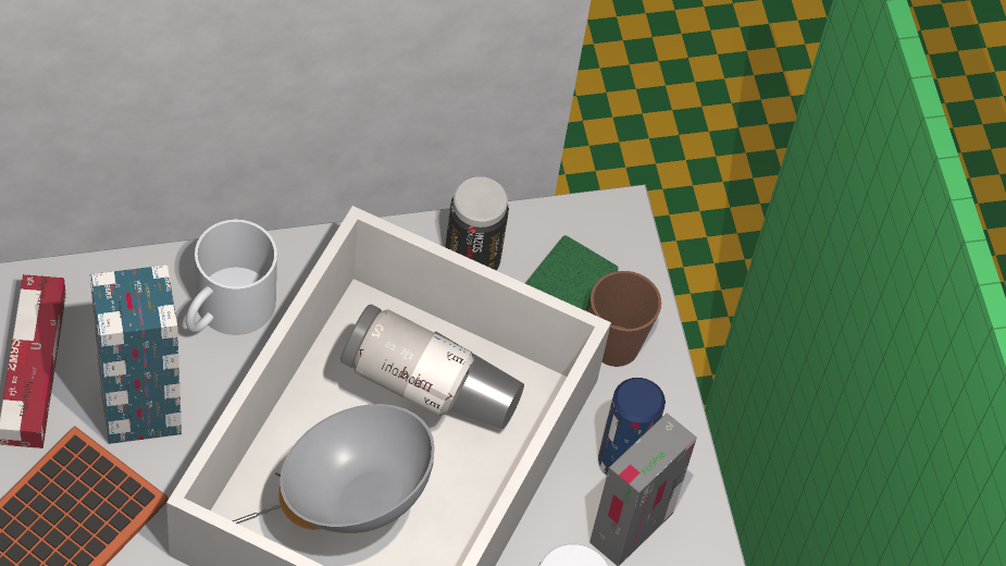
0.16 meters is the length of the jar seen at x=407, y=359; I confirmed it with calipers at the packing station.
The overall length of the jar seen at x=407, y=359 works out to 0.16 meters.
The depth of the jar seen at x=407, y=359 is 3.44 meters.
